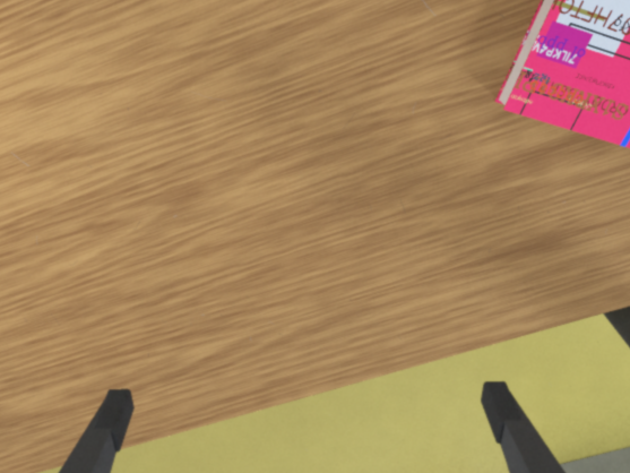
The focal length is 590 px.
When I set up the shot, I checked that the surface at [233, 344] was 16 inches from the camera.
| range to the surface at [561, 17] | 11.6 inches |
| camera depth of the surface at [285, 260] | 14.8 inches |
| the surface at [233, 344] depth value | 16 inches |
